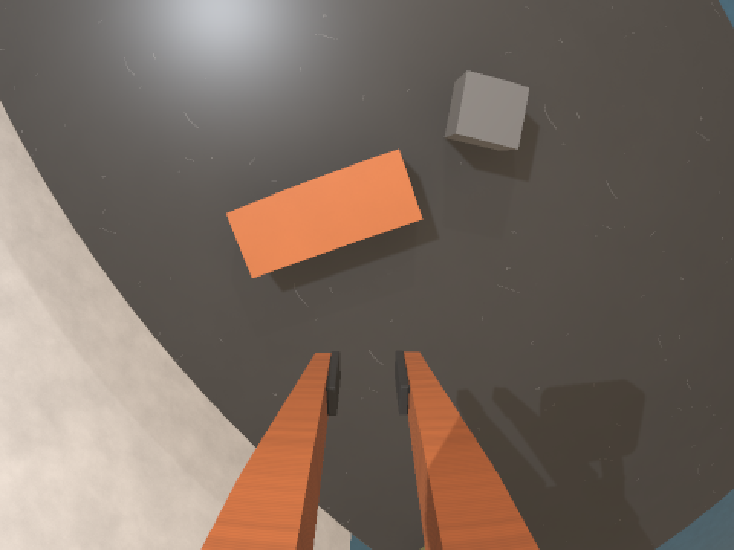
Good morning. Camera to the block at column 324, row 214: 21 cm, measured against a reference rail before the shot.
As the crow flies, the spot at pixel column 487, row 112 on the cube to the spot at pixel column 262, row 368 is 20 cm.
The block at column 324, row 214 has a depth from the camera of 21 cm.
